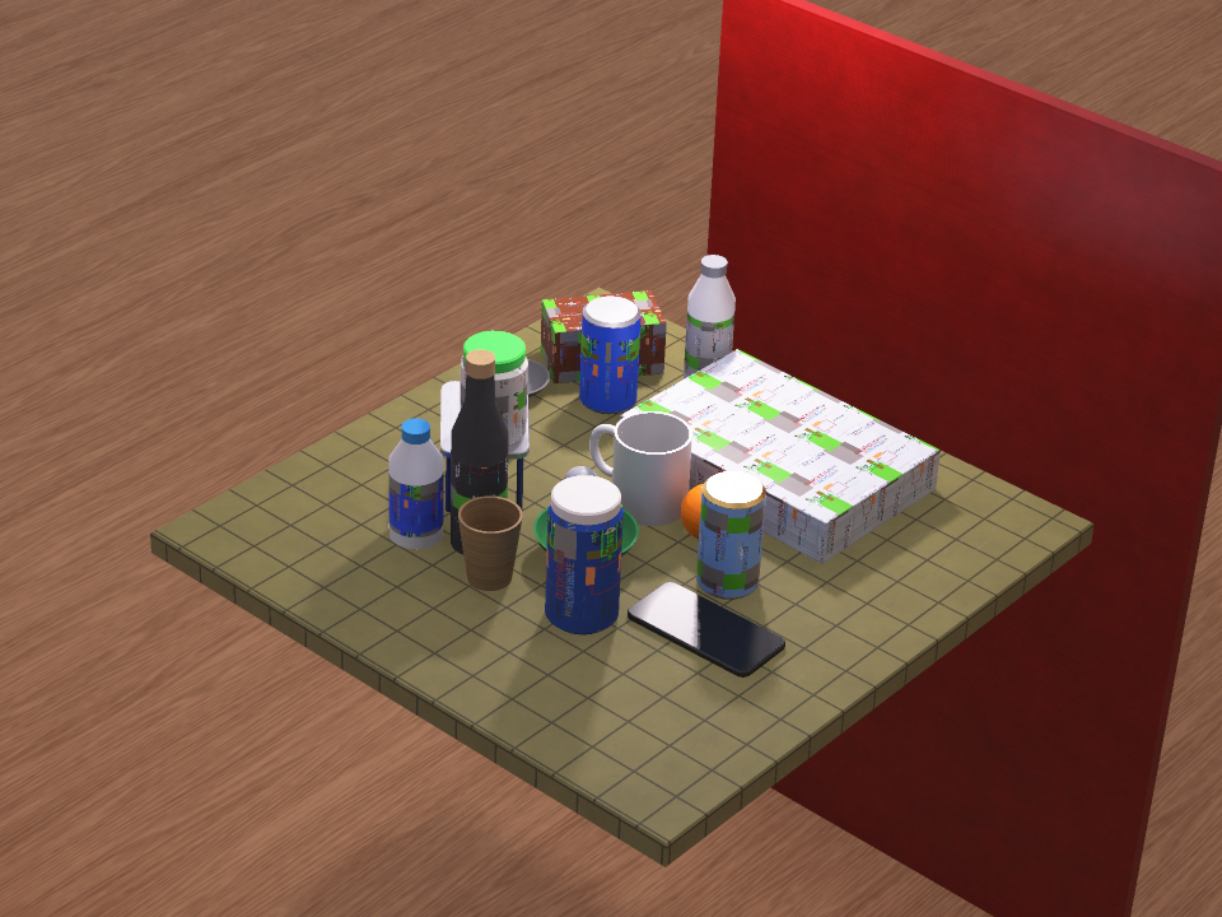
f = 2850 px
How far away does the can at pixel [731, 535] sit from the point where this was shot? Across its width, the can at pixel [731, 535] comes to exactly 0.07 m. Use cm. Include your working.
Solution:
Actual size ≈ 7.0 cm (your figure)
Edges: (699, 533), (761, 537)
Size in pixels = sqrt((761 - 699)^2 + (537 - 533)^2) = 62 px
Distance from the camera = focal length * actual size / size in pixels = 2850 * 7.0 / 62 = 321.8 cm
